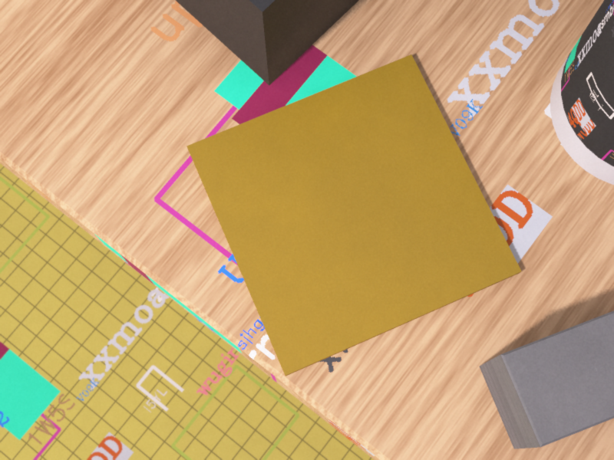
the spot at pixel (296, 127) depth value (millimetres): 333
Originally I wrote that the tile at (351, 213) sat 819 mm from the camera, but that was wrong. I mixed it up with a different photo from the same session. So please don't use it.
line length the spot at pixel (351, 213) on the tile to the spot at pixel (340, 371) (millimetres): 56
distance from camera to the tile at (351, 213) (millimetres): 325
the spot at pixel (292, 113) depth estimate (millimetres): 335
